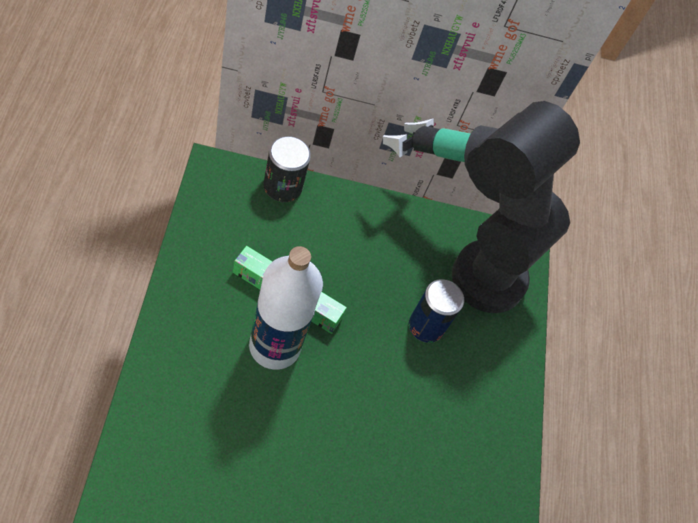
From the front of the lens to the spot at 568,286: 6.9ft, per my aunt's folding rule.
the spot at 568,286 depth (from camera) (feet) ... 6.9
